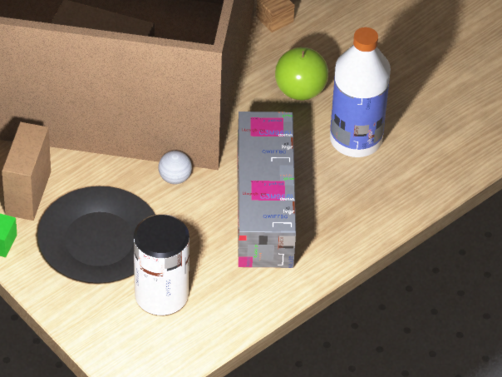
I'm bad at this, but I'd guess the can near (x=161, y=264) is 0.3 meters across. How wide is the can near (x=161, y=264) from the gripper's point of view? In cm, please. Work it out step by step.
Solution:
Depth ~ 276.9 cm
Edges: (134, 264), (188, 264)
Span in the image = 188 - 134 = 54 px
Focal length ~ 2330 px
Physical span = depth * span in the image / focal length = 276.9 * 54 / 2330 = 6.4 cm
